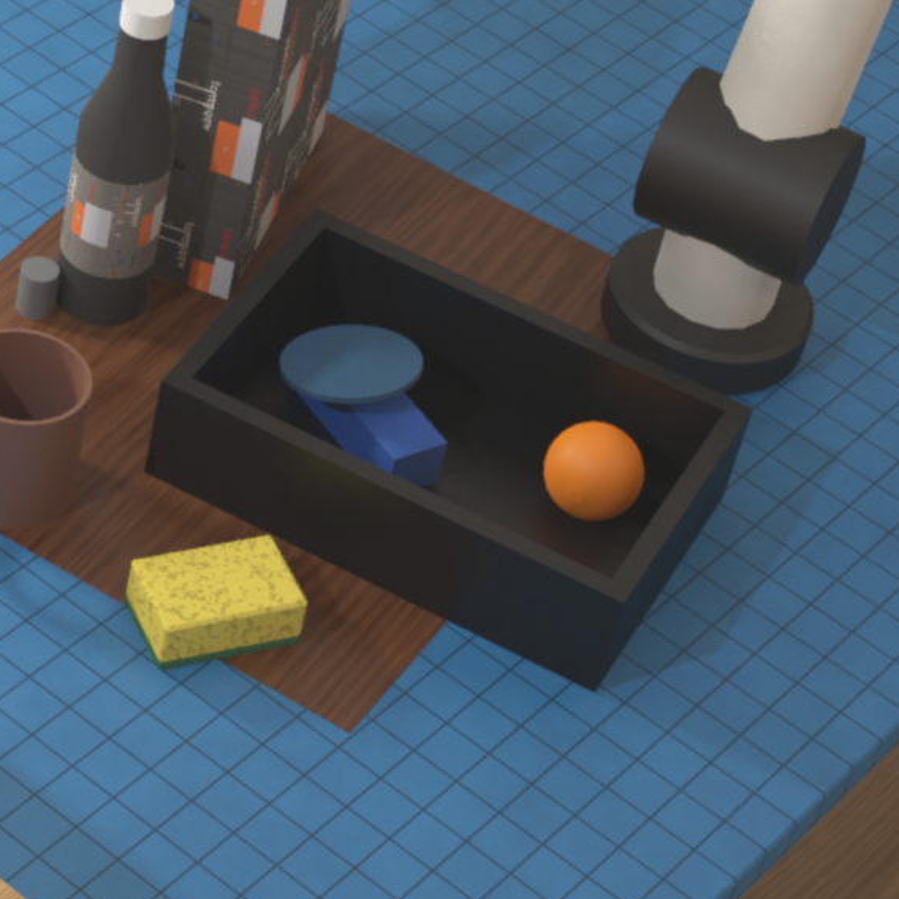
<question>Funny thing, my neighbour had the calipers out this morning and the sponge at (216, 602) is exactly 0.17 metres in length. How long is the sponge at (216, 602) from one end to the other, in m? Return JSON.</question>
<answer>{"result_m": 0.17}</answer>
